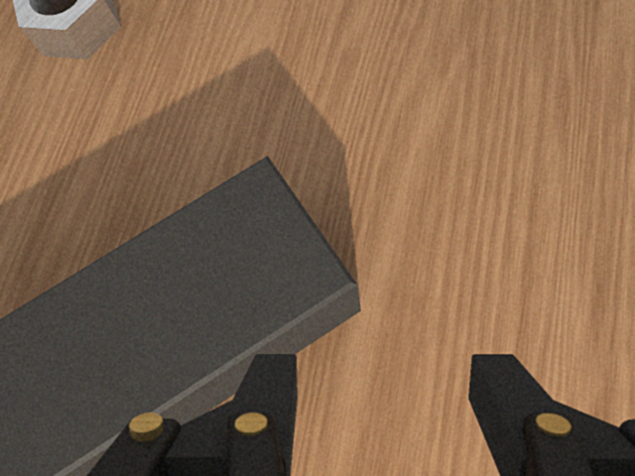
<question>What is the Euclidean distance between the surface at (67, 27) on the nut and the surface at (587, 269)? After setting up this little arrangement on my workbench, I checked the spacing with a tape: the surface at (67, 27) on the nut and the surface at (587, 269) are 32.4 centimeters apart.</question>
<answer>32.4 centimeters</answer>
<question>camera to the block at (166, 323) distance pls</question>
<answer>around 23.9 centimeters</answer>
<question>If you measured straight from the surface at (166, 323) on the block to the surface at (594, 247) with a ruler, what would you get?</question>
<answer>around 21.4 centimeters</answer>
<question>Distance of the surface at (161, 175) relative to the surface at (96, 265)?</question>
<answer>around 9.1 centimeters</answer>
